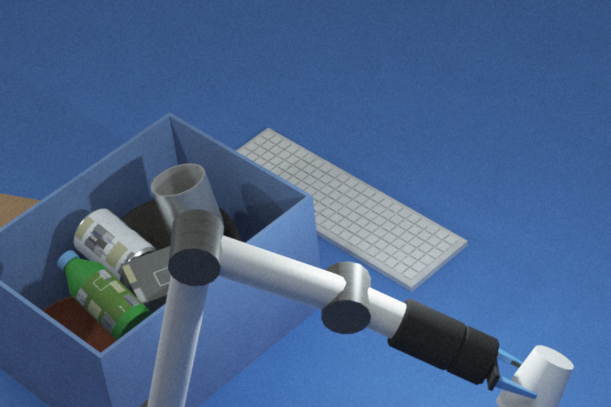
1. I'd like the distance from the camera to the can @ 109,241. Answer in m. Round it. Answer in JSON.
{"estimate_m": 2.4}
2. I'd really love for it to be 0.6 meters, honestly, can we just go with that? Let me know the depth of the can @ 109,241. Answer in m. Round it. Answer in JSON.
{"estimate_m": 2.4}
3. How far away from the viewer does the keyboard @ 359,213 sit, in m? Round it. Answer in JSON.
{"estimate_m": 2.6}
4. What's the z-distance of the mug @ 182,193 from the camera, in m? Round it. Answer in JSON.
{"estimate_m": 2.4}
